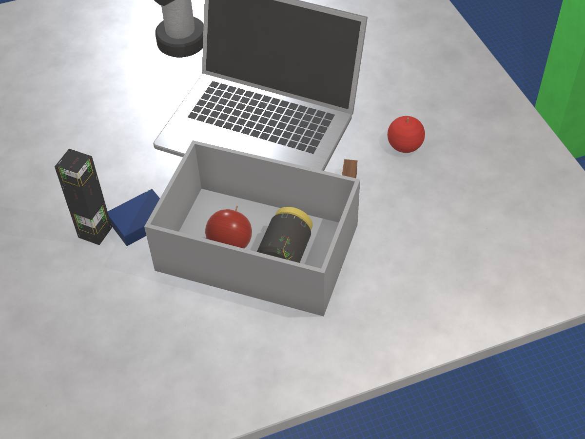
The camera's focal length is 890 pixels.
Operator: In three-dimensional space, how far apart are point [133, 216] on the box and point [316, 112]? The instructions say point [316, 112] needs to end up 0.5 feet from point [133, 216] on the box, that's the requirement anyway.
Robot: 1.4 feet
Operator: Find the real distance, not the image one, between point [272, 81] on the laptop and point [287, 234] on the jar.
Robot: 1.4 feet
